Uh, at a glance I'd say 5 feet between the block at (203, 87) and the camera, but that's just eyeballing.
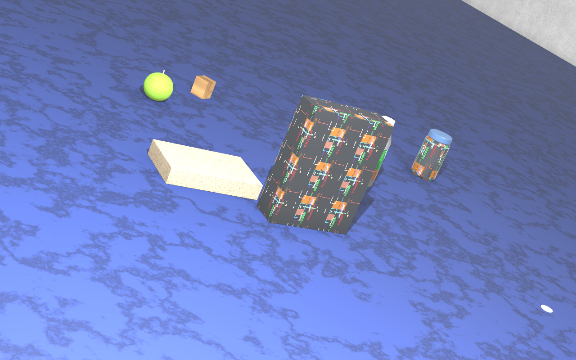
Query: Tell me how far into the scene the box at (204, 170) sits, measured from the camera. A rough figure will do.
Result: Approximately 5 feet.
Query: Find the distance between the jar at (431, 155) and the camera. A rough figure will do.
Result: It's about 7 feet away.
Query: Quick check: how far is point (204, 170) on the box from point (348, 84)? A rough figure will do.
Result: Straight line: 4 feet.
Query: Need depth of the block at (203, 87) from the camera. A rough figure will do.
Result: 7 feet, roughly.
